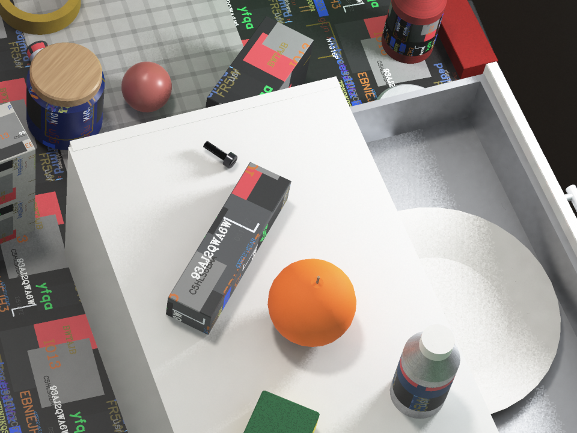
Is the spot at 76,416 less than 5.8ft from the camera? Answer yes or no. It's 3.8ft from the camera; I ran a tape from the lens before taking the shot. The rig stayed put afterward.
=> Yes
